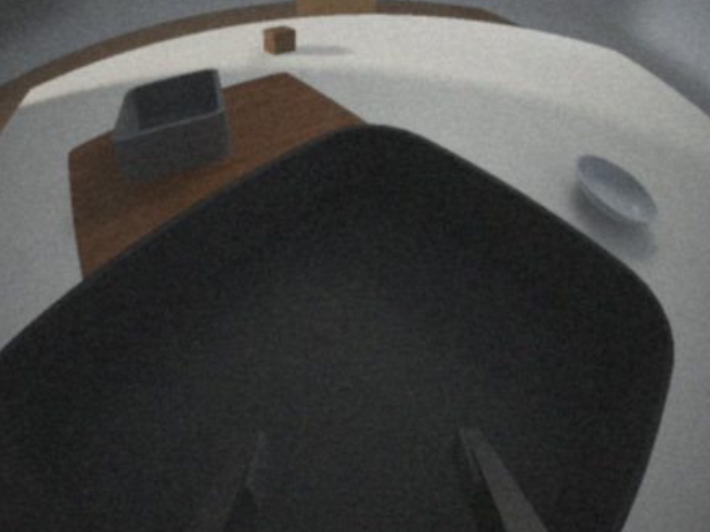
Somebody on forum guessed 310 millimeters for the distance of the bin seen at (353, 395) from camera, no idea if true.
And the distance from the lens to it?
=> 171 millimeters
